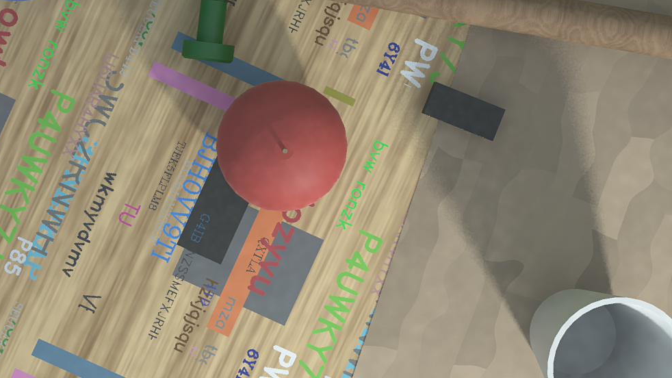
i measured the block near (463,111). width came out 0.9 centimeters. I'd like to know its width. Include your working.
True span = 0.9 cm (your figure)
So the width is 0.9 cm.
